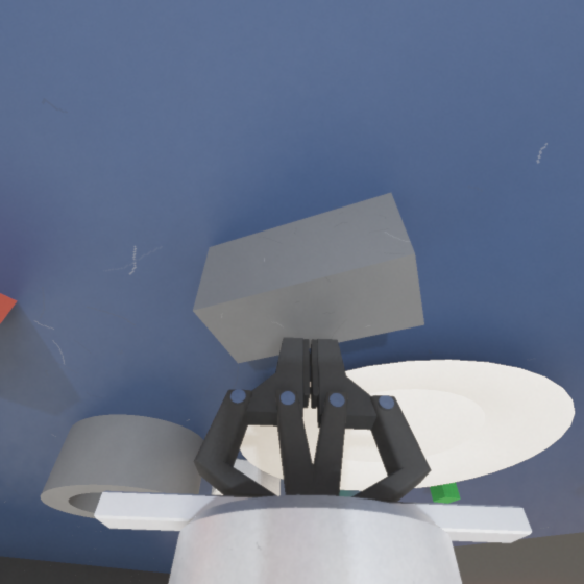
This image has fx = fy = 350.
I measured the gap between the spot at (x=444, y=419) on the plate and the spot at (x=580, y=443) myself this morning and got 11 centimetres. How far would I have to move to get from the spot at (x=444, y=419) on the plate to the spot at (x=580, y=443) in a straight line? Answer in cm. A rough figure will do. It comes to 11 centimetres.
